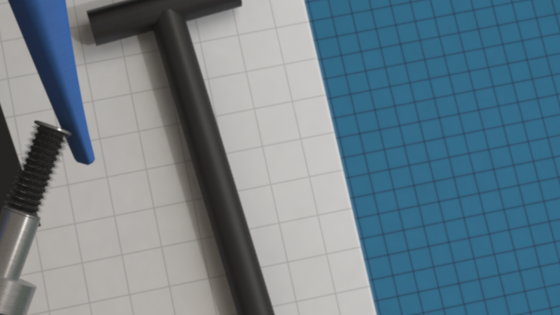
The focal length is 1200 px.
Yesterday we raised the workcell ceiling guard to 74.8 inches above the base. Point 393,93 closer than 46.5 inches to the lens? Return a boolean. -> false
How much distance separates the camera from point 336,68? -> roughly 69.8 inches
